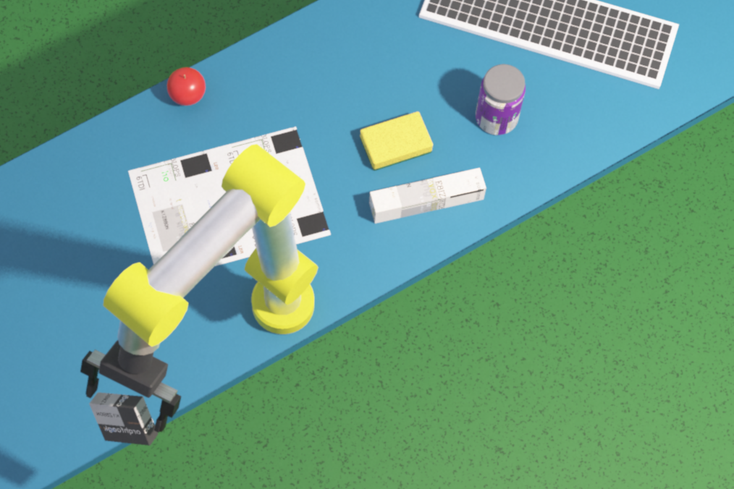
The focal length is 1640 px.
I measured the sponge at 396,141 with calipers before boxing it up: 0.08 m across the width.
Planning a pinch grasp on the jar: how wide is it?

Around 0.07 m

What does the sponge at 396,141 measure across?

0.08 m

